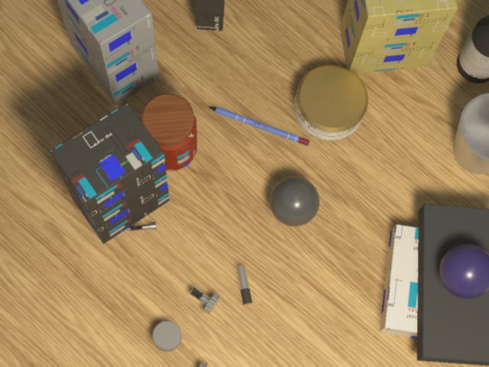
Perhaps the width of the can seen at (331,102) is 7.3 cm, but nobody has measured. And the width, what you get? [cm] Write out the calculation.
Distance: about 109.1 cm
Endpoints: (298, 86), (362, 118)
Span in pixels = sqrt((362 - 298)^2 + (118 - 86)^2) = 72 px
Focal length: about 940 px
Actual span = distance * span in pixels / focal length = 109.1 * 72 / 940 = 8.4 cm
